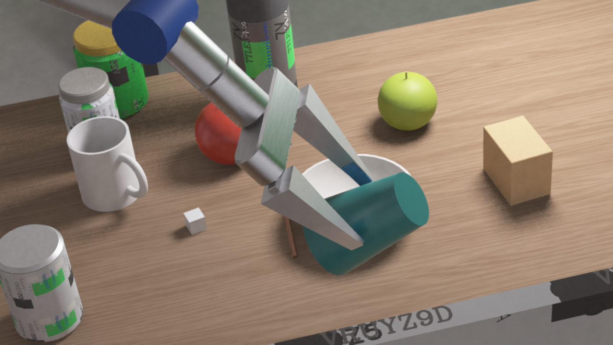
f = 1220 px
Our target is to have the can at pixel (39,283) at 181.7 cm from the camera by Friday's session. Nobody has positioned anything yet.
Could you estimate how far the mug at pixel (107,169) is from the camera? 142.6 cm.
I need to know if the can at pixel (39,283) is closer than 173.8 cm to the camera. Yes.
